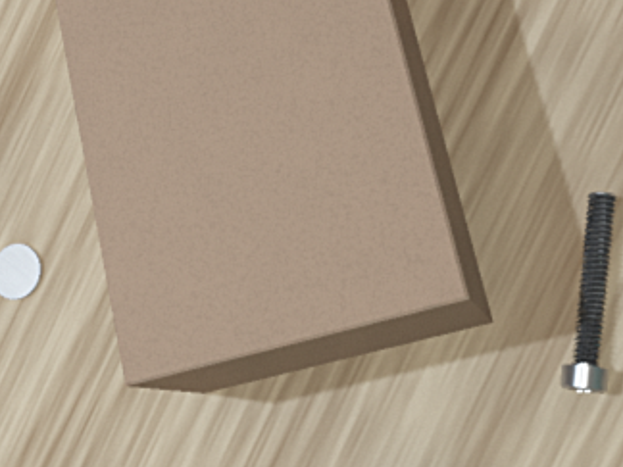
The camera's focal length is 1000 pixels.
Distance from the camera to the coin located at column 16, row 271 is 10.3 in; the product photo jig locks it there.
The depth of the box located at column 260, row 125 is 8 in.
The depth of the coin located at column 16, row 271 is 10.3 in.
